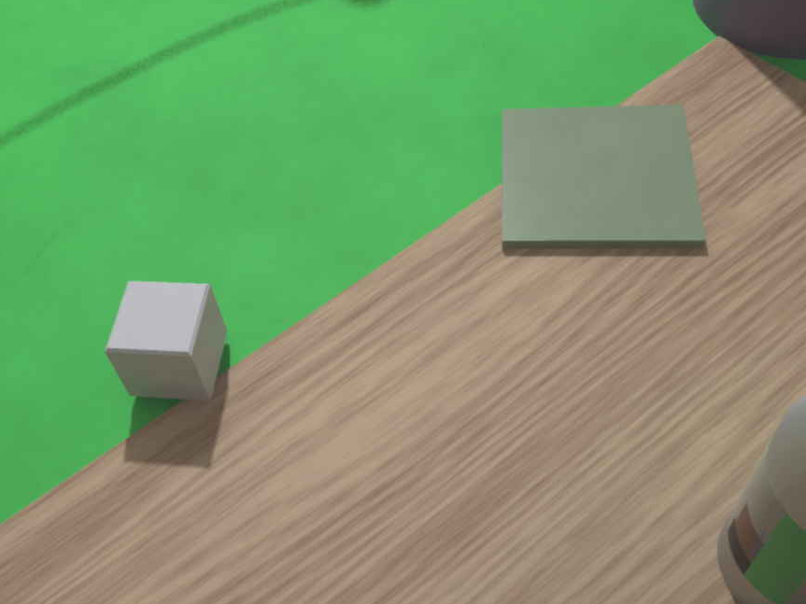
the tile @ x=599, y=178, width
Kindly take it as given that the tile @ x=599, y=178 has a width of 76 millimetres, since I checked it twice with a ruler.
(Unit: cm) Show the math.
Physical size = 7.6 cm (from the question)
Answer: 7.6 cm
